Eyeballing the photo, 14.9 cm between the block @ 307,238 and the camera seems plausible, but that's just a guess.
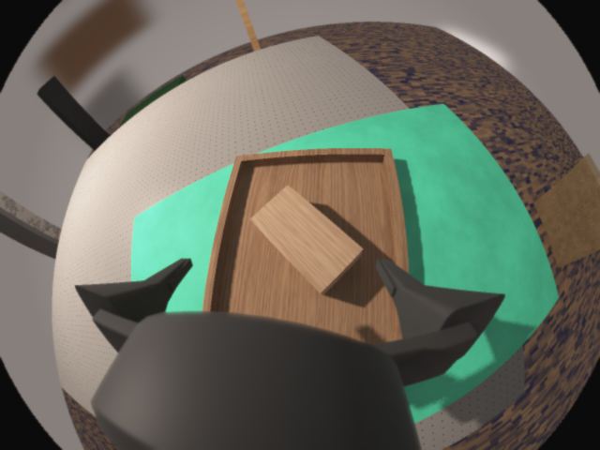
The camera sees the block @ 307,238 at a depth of 13.5 cm.
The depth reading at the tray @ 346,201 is 16.8 cm.
